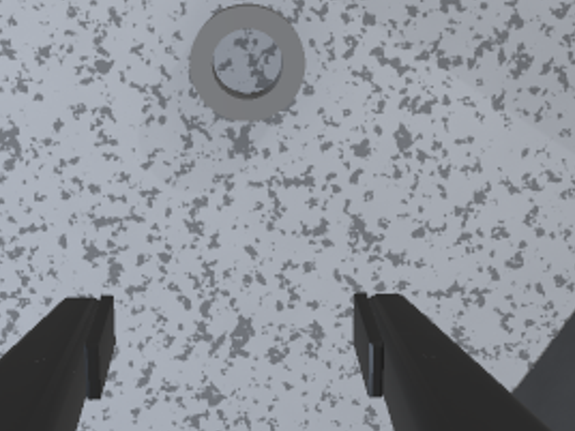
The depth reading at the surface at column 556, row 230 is 0.454m.
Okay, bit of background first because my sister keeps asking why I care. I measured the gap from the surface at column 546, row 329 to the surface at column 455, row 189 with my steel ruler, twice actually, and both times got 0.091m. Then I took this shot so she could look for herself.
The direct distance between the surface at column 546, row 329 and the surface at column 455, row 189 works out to 0.091m.
